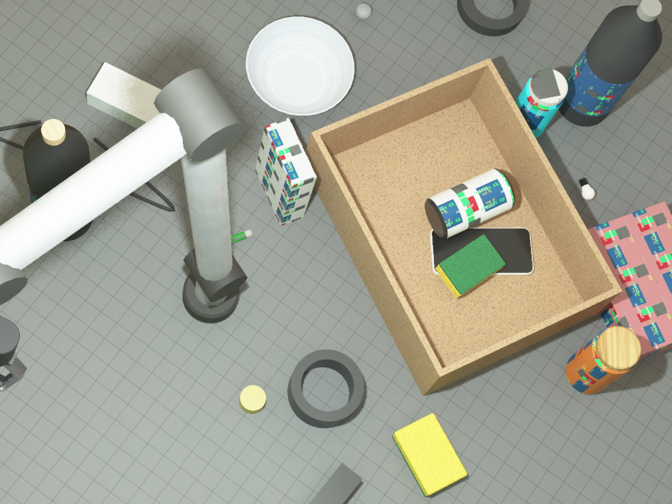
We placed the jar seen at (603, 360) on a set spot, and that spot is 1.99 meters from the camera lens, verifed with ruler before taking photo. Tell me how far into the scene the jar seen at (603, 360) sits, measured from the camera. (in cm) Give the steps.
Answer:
Distance ≈ 199.0 cm (your figure)
No estimate is needed, so the answer is 199.0 cm.
